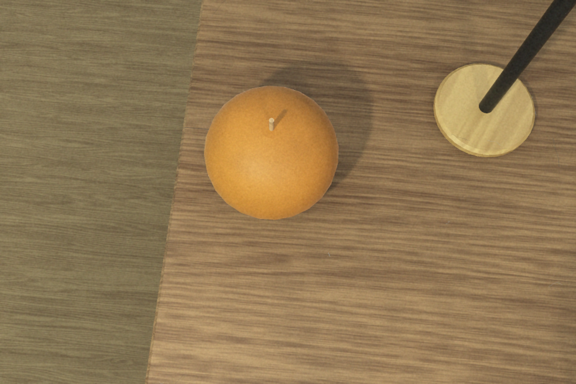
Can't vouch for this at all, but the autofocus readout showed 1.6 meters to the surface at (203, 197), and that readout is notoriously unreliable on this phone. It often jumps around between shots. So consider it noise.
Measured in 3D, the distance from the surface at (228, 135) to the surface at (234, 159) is 0.014 meters.
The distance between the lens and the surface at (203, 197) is 0.374 meters.
